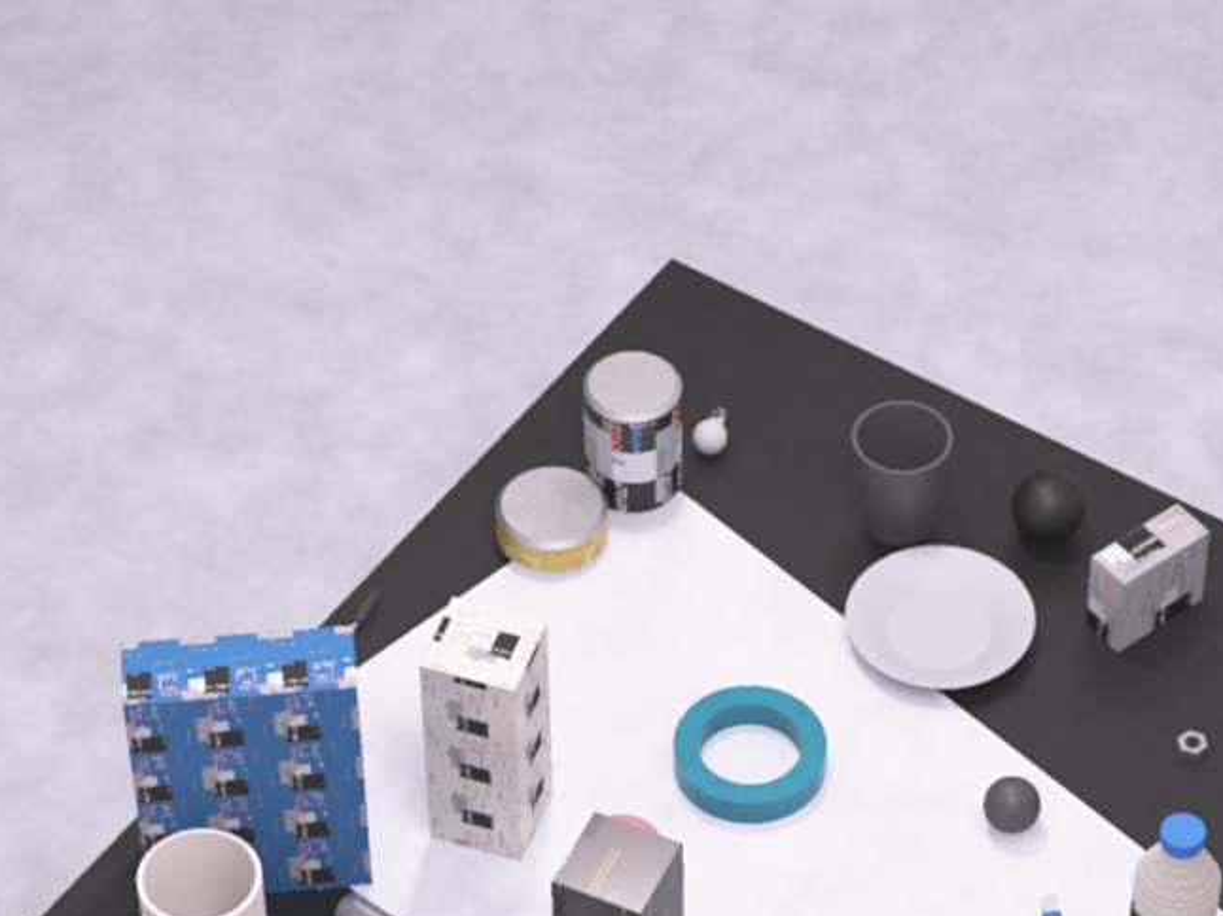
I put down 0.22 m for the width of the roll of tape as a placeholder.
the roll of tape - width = 0.11 m
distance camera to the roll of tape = 3.55 m
